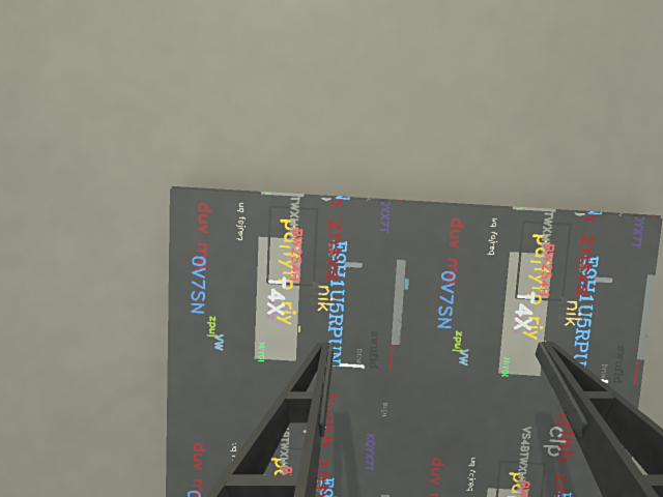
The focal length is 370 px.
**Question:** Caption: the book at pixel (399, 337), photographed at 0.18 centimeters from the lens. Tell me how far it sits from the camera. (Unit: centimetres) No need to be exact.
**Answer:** I think there's been a mix-up: it looks like 13 centimeters, not 0.18 centimeters.

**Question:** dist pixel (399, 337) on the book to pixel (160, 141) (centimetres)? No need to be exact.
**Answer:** My estimate is 12 centimeters.

